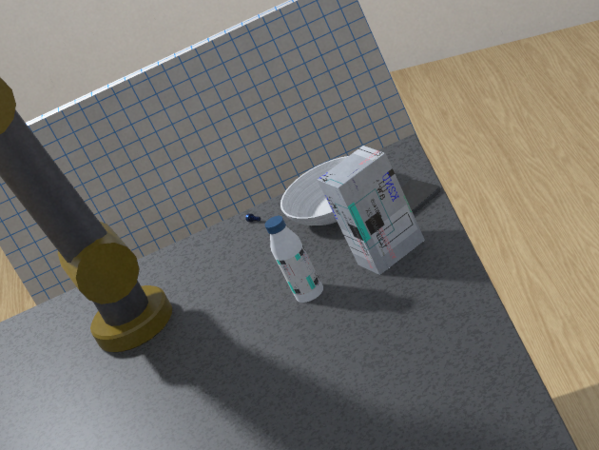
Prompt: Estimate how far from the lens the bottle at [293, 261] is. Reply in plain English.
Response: 2.35 m, roughly.

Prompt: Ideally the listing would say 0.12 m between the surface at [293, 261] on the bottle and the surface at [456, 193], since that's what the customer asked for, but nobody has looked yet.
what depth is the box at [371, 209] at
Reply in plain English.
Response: Depth: 2.32 m.

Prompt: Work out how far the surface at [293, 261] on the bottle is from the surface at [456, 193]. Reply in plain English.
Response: It's about 2 m.

